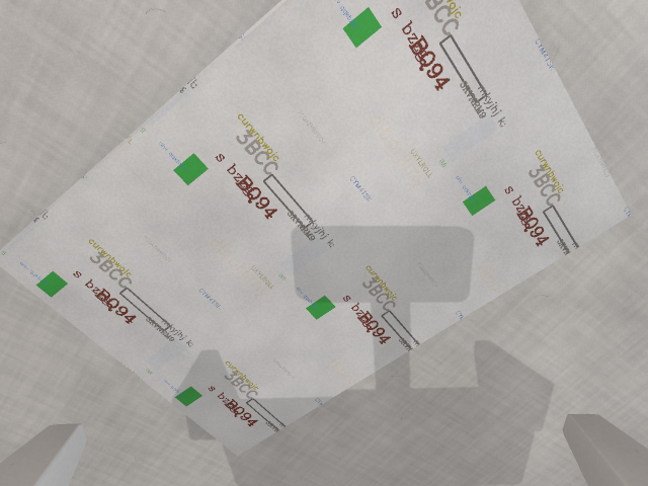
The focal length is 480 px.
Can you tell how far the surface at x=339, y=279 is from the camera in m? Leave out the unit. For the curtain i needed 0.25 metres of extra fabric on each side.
0.191

